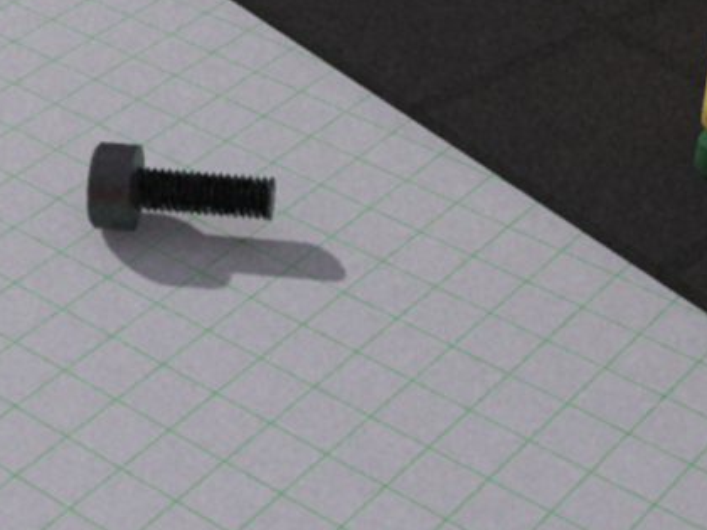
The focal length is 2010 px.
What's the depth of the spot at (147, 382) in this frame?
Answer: 23.9 cm
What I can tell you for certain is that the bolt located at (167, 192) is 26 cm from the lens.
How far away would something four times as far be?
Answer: 104 cm
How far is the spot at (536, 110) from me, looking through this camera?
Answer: 28.6 cm
